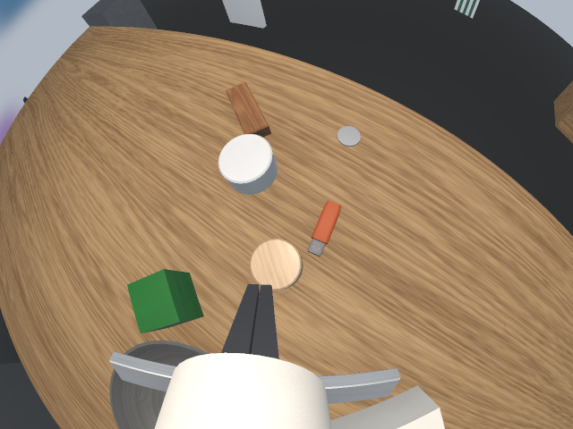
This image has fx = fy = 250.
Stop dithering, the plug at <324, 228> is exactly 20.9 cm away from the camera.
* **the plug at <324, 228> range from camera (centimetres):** 20.9
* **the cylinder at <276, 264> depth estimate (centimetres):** 19.5
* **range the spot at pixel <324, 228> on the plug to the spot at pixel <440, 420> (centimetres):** 18.5
